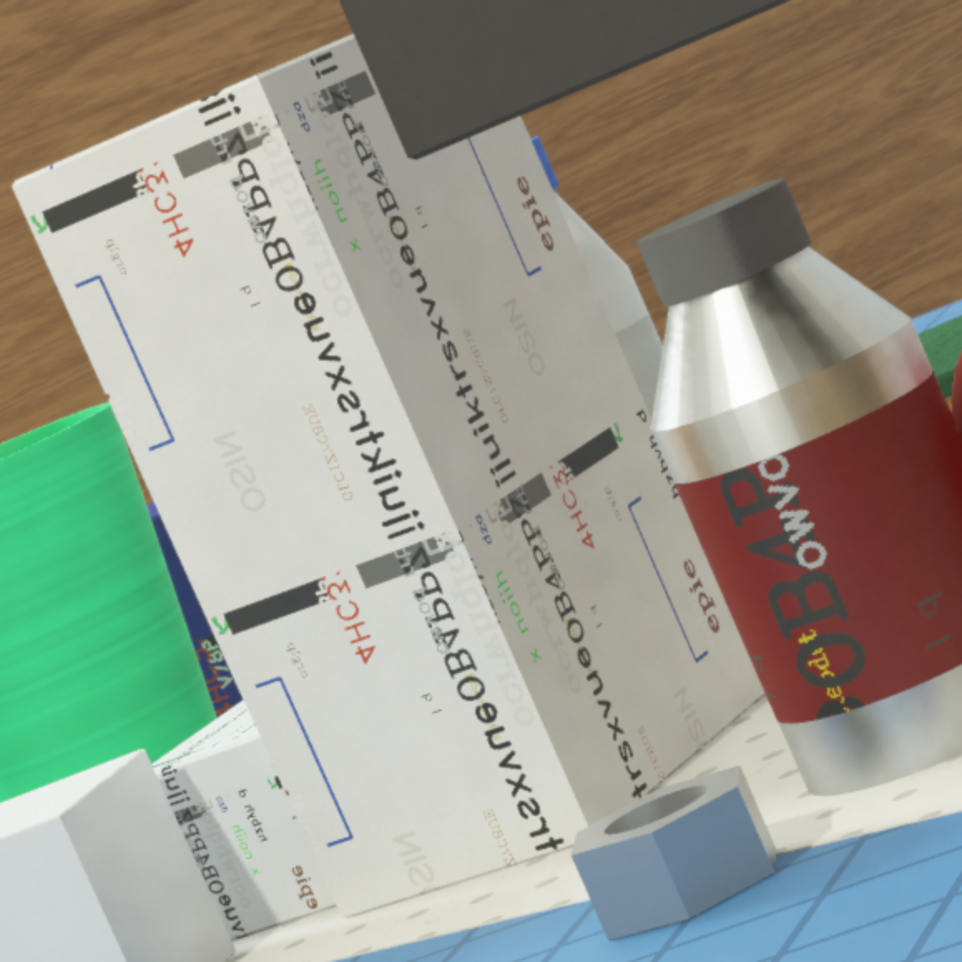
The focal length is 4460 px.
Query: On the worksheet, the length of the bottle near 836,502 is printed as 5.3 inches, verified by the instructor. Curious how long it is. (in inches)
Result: 5.3
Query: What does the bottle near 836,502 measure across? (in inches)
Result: 2.5
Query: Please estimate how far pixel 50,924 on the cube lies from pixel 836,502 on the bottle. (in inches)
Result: 9.2
